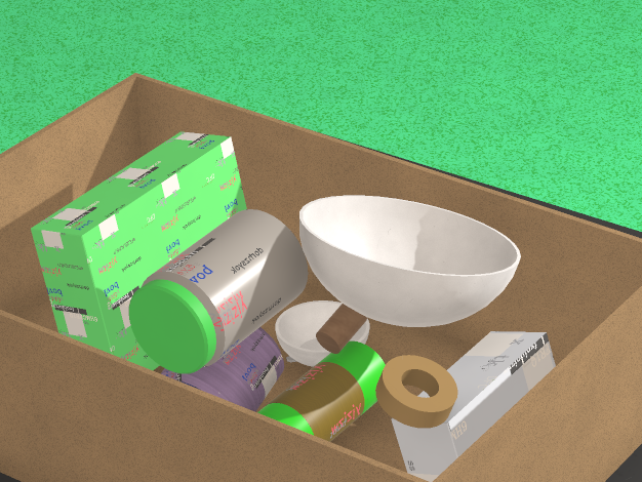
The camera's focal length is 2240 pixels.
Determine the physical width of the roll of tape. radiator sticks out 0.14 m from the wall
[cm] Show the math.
Depth: about 180.3 cm
Edges: (381, 375), (451, 407)
Size in the image = sqrt((451 - 381)^2 + (407 - 375)^2) = 77 px
Physical size = depth * size in the image / focal length = 180.3 * 77 / 2240 = 6.2 cm
